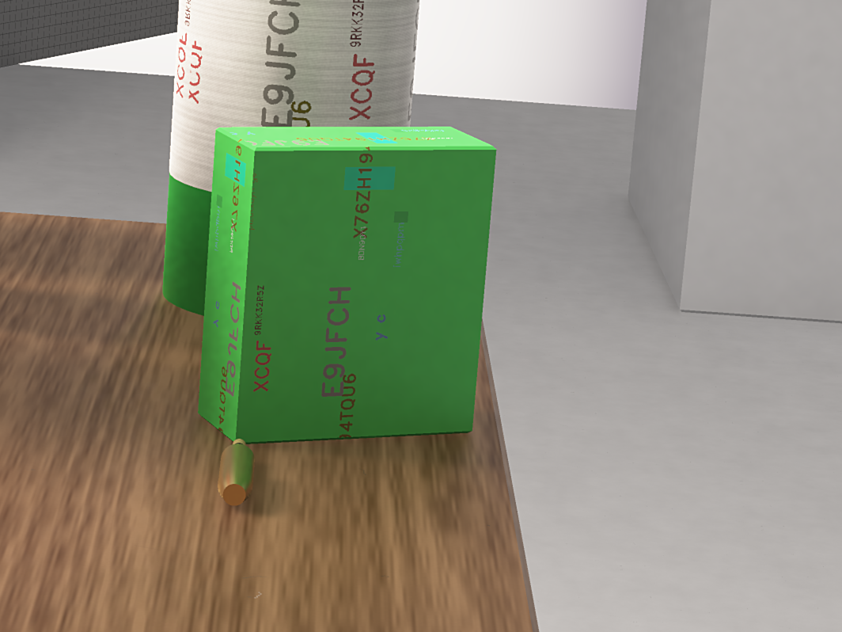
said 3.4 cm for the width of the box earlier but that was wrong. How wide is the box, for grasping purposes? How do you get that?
Depth ≈ 80.1 cm
Edge pixels: (207, 276), (483, 293)
Span in the image = sqrt((483 - 207)^2 + (293 - 276)^2) = 277 px
Focal length ≈ 2920 px
Actual span = depth * span in the image / focal length = 80.1 * 277 / 2920 = 7.6 cm
